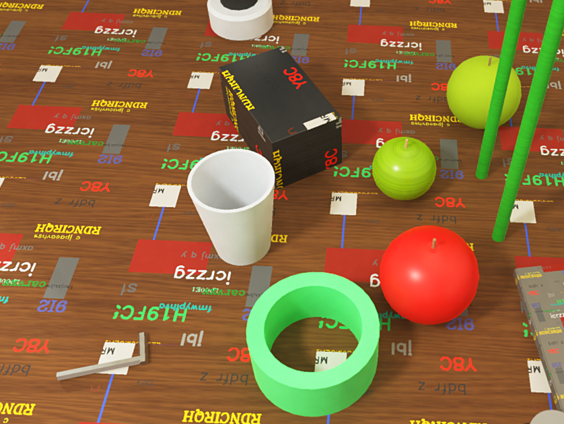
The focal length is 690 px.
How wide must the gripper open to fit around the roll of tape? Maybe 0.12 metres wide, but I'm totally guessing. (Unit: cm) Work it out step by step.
Distance: about 52.0 cm
Edges: (248, 344), (378, 344)
Size in the image = 378 - 248 = 130 px
Physical size = distance * size in the image / focal length = 52.0 * 130 / 690 = 9.8 cm
